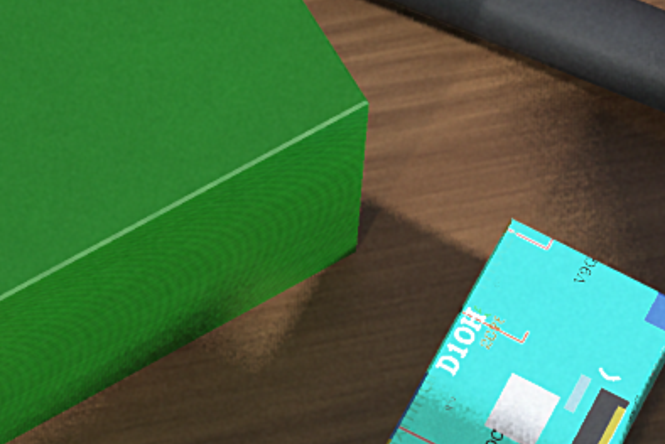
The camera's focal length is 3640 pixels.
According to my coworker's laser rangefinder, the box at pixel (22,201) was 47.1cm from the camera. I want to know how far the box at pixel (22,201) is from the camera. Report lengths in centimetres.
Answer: 47.1cm
